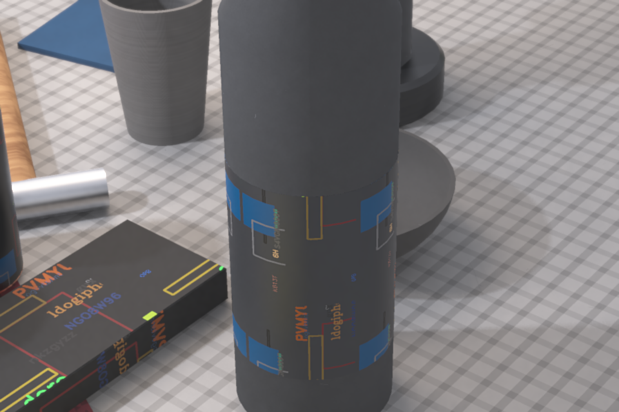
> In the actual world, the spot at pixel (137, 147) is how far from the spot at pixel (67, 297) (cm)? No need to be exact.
21
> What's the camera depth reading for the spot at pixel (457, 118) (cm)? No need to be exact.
108
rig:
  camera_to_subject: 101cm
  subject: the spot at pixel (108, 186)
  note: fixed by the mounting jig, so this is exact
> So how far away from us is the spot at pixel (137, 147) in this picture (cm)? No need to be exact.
105
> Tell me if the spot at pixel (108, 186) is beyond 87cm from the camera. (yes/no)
yes
